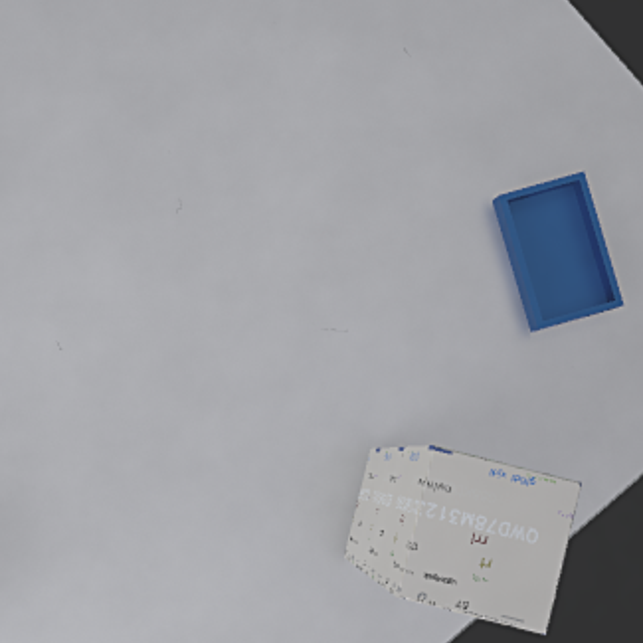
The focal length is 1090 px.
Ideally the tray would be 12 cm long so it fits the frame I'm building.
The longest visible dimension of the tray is 9 cm.
